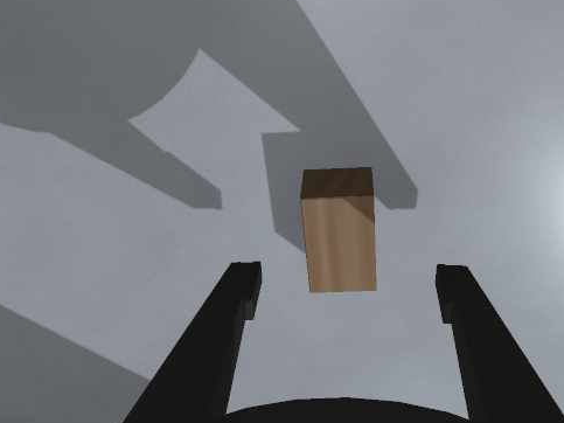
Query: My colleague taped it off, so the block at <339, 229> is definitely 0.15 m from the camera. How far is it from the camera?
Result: 0.15 m
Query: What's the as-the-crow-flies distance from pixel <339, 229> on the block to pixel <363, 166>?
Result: 0.02 m
